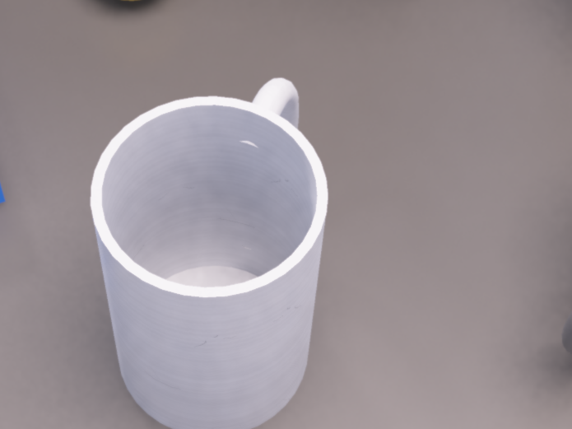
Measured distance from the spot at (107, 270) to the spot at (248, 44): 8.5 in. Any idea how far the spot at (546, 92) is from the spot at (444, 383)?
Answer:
6.5 in
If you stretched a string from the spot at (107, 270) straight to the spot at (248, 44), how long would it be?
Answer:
8.5 in
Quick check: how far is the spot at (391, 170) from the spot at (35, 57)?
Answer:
7.1 in
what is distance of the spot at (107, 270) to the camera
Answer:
17.3 in
